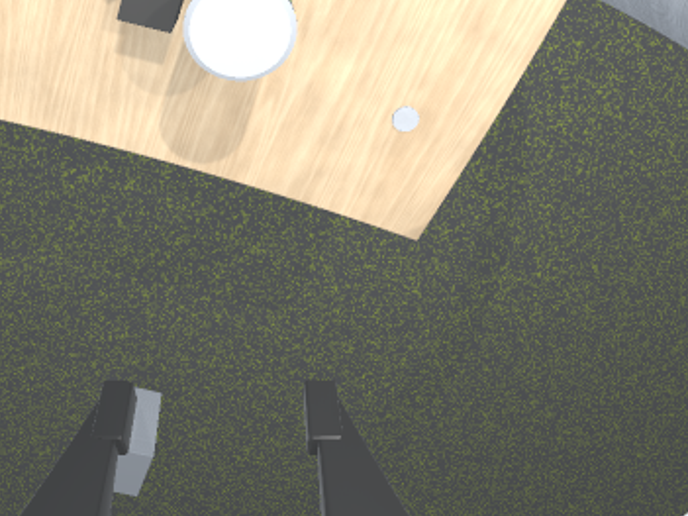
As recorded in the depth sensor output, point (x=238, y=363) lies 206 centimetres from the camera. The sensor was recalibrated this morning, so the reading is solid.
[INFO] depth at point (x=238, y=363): 206 centimetres.
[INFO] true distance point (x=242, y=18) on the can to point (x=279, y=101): 18.7 centimetres.
